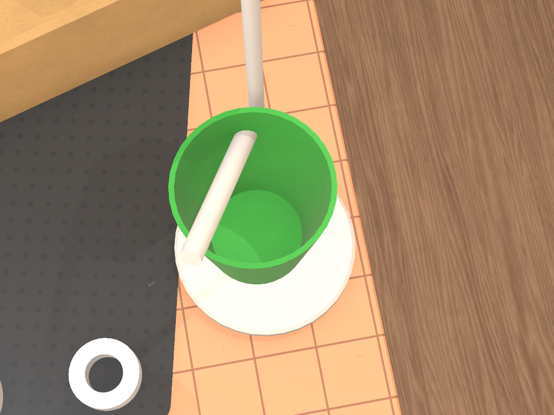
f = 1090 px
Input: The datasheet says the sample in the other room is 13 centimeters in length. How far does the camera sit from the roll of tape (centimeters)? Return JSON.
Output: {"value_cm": 90.9}
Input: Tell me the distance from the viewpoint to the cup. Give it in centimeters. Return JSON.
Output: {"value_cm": 68}
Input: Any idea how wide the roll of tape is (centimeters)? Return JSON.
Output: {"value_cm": 5.9}
